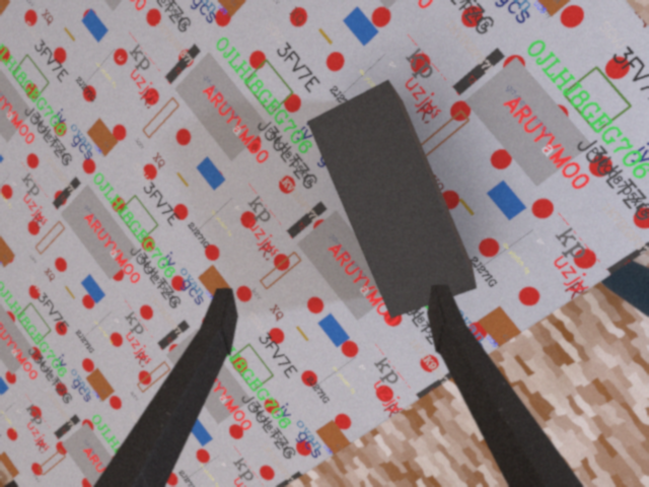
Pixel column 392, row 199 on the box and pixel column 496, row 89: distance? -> approximately 0.146 m
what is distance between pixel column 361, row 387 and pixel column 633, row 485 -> approximately 1.236 m
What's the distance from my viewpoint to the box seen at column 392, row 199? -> approximately 0.332 m
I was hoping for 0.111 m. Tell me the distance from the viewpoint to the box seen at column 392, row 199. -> approximately 0.332 m
